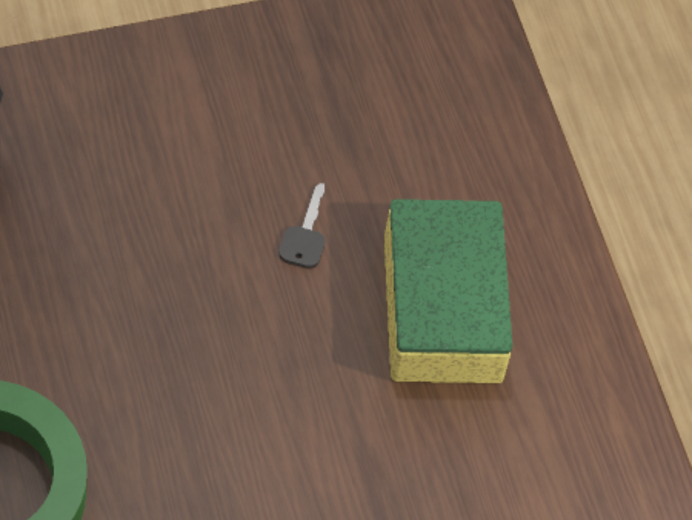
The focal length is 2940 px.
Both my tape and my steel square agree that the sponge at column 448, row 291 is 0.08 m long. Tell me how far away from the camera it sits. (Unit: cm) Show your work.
Actual size ~ 8.0 cm (given)
Opposite edges: (443, 200), (452, 381)
Apparent size = sqrt((452 - 443)**2 + (381 - 200)**2) = 181 px
Distance = focal length * actual size / apparent size = 2940 * 8.0 / 181 = 129.9 cm
